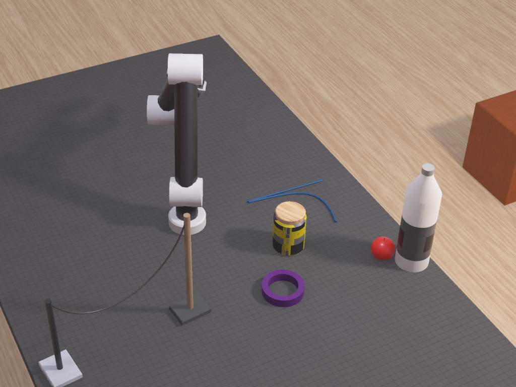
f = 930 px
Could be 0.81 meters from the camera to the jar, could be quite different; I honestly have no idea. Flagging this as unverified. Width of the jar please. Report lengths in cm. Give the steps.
Depth ≈ 237.3 cm
Edge pixels: (273, 227), (305, 229)
Apparent size = √((305 - 273)² + (229 - 227)²) = 32 px
Physical size = depth × apparent size / focal length = 237.3 × 32 / 930 = 8.2 cm
